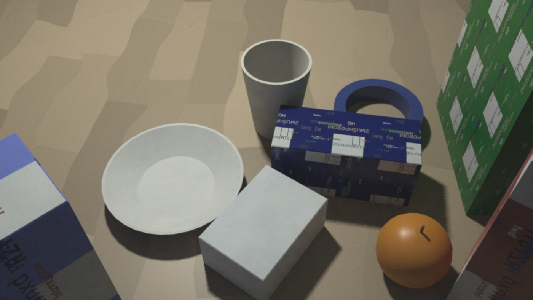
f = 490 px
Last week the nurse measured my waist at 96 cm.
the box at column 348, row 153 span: 14 cm
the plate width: 14 cm
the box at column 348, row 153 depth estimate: 46 cm
